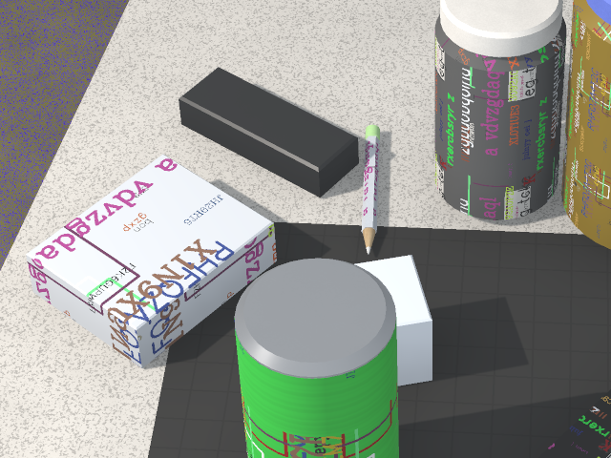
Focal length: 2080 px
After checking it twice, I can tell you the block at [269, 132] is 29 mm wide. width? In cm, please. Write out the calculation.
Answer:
Actual size ≈ 2.9 cm (from the question)
There's nothing to calculate: the width is 2.9 cm.
